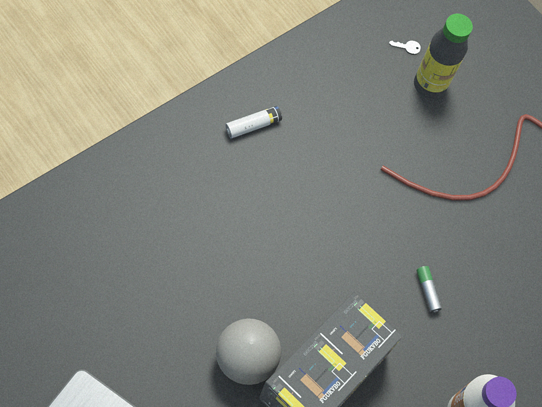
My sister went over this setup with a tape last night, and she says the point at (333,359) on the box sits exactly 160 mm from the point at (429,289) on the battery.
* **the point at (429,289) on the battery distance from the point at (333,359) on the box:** 160 mm
